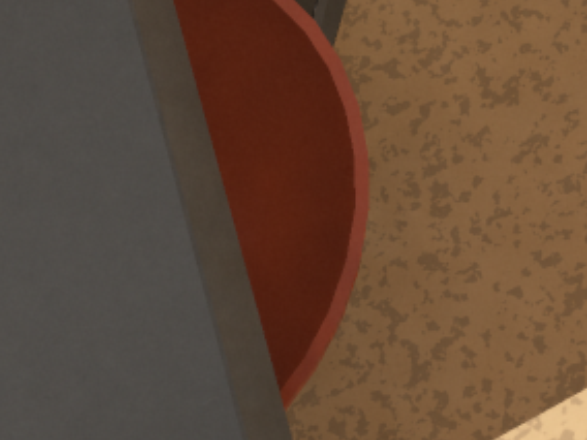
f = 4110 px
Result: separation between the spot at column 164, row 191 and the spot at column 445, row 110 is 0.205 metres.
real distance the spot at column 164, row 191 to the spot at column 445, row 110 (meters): 0.205
